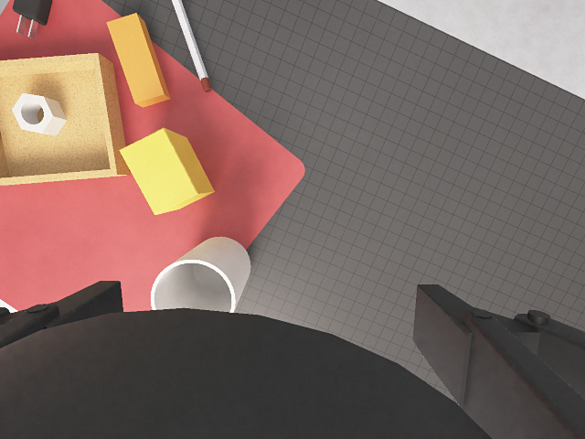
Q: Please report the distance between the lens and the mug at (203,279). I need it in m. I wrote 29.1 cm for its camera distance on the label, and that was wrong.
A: 0.361 m.
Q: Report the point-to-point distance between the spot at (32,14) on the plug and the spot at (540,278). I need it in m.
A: 0.67 m.
